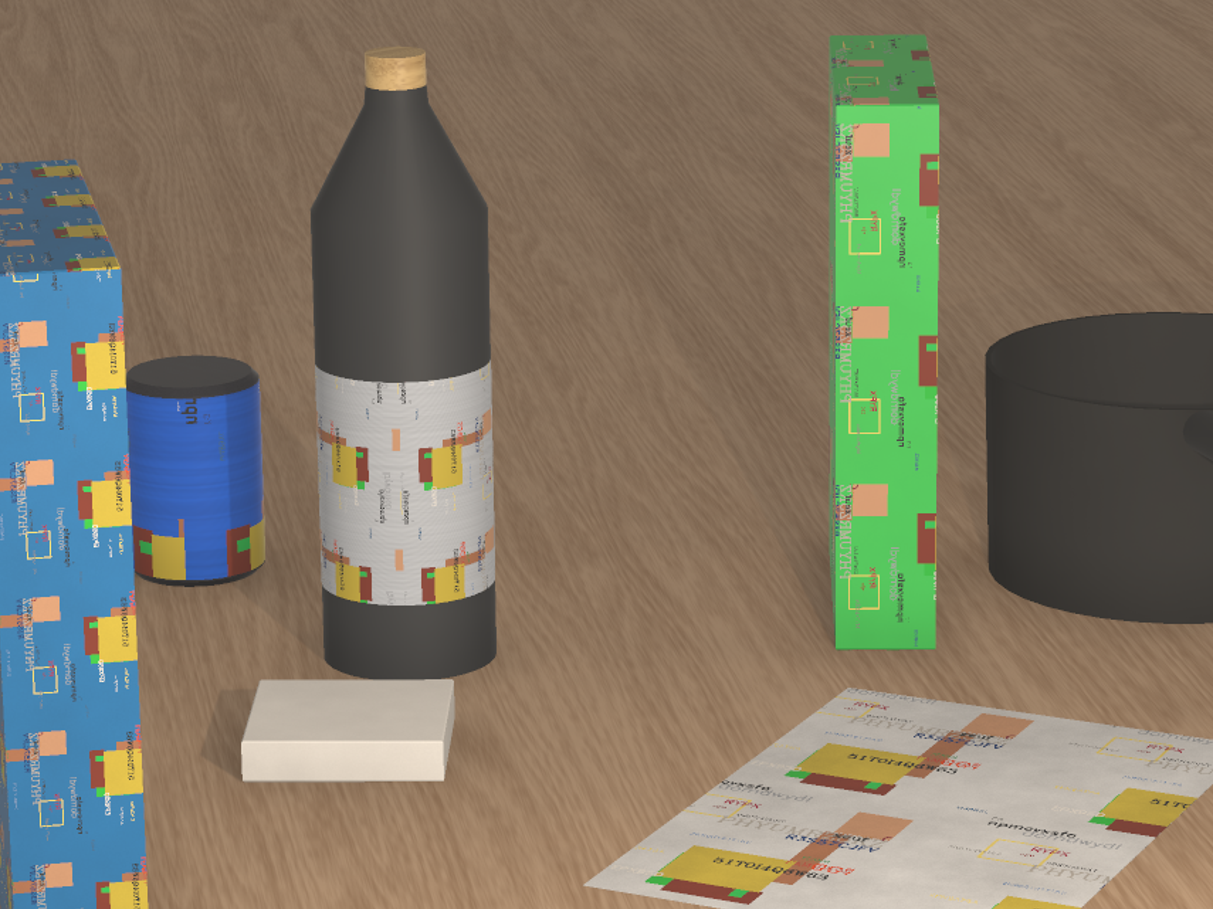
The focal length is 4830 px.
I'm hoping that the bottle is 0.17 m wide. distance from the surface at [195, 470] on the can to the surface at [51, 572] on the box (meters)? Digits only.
0.57
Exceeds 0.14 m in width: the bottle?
nope
